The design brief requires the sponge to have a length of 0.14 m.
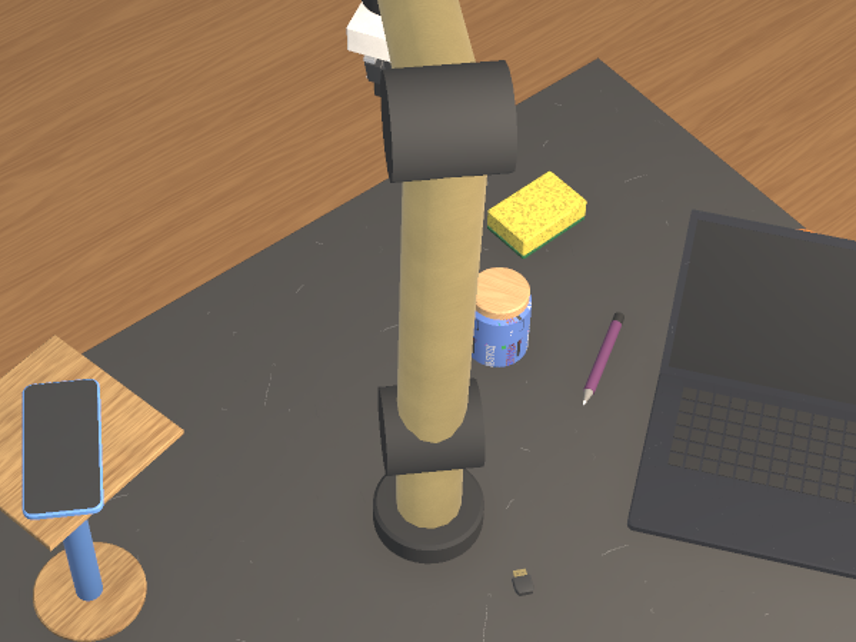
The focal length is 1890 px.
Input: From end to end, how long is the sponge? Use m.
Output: 0.11
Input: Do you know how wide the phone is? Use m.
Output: 0.07
